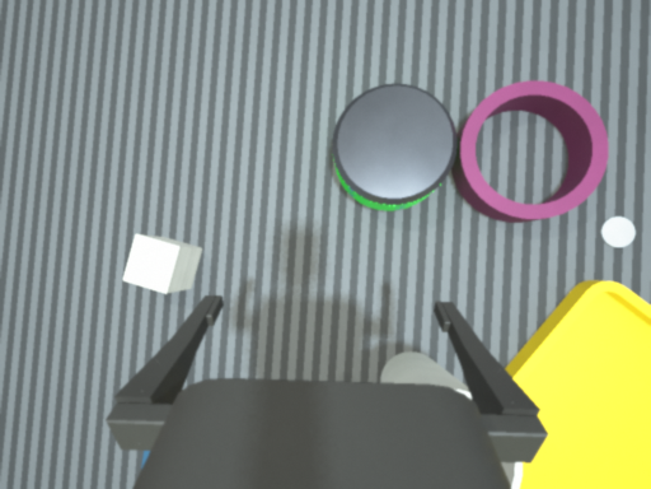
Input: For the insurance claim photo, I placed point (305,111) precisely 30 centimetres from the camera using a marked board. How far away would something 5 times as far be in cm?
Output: That comes to 150 cm.
